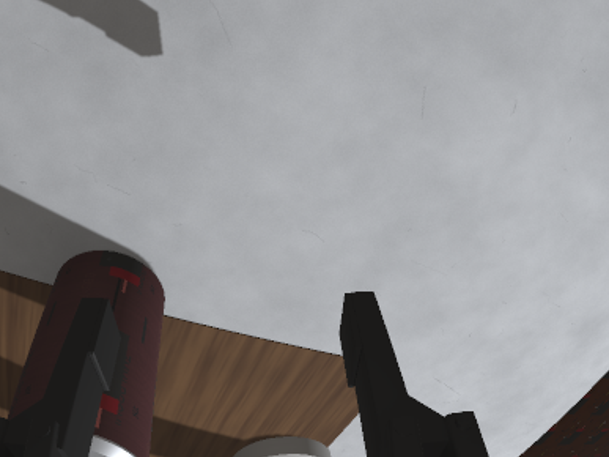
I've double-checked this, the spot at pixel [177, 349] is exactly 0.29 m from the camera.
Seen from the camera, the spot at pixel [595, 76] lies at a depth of 0.225 m.
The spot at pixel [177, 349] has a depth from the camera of 0.29 m.
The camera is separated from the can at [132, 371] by 0.19 m.
